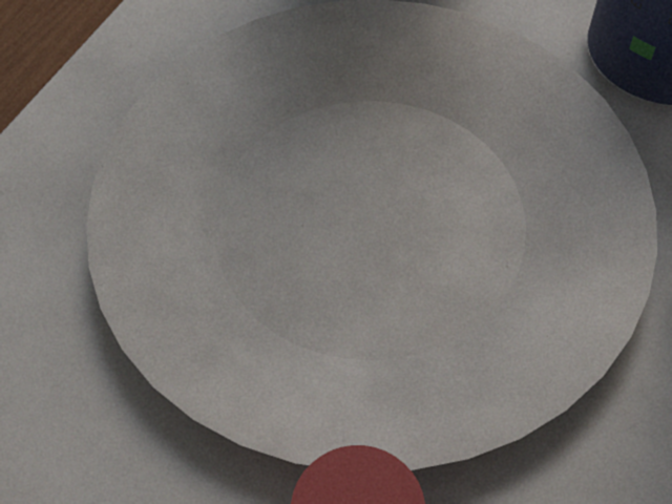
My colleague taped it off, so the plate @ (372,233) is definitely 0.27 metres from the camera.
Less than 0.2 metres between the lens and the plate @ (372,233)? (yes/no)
no

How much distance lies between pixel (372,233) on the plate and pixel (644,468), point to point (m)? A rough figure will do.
roughly 0.1 metres

